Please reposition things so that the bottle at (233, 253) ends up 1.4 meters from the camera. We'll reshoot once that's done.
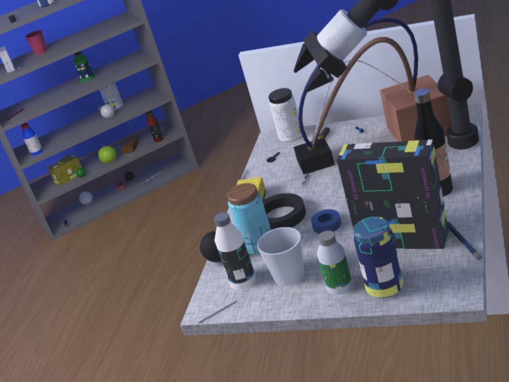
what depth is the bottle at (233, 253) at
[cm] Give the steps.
Actual size ≈ 5.2 cm
Edges: (219, 255), (245, 246)
Size in the image = √((245 − 219)² + (255 − 246)²) = 28 px
Focal length ≈ 820 px
Distance = focal length × actual size / size in the image = 820 × 5.2 / 28 = 152.3 cm
